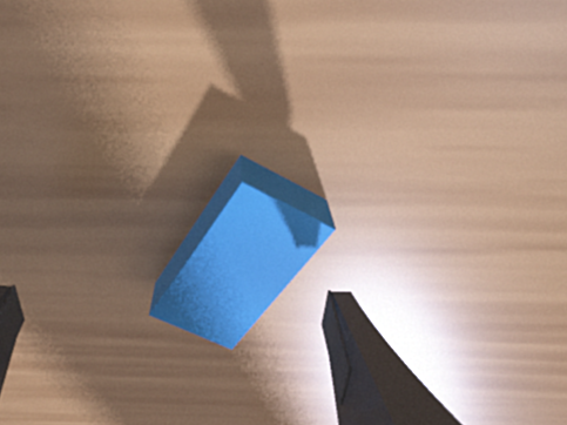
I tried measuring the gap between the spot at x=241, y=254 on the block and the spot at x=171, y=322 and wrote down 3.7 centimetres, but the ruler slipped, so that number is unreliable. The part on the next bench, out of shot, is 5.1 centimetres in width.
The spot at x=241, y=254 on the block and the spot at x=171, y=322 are 3.3 centimetres apart.
